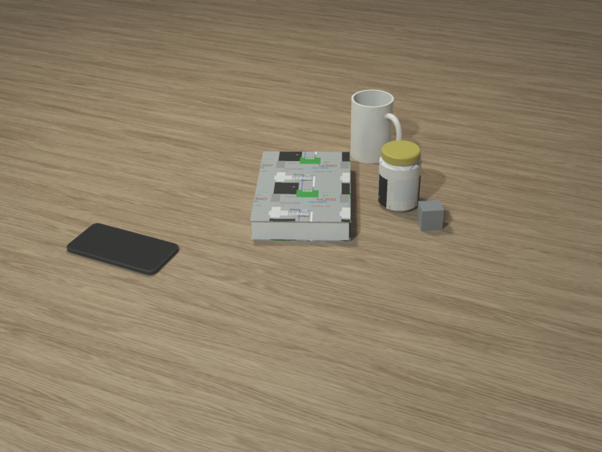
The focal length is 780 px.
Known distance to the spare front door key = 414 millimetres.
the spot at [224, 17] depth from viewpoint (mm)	1992
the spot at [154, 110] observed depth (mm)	1535
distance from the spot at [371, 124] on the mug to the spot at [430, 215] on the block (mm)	225
